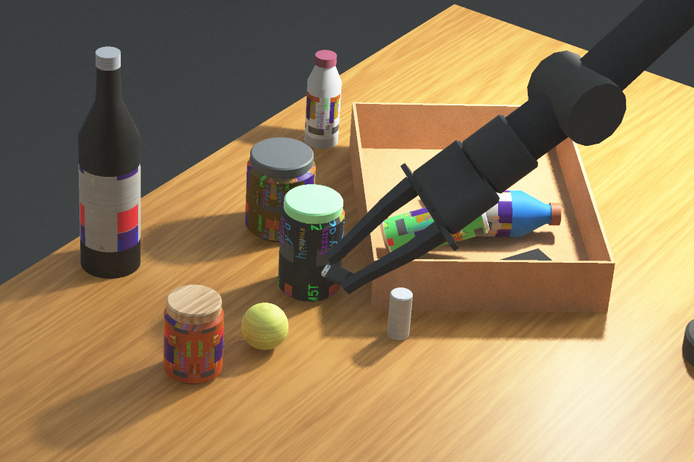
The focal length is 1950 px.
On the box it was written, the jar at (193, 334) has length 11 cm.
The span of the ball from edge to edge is 5 cm.
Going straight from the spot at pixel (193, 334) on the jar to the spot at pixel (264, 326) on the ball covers 10 cm.
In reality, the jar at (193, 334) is 7 cm wide.
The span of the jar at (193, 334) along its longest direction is 11 cm.
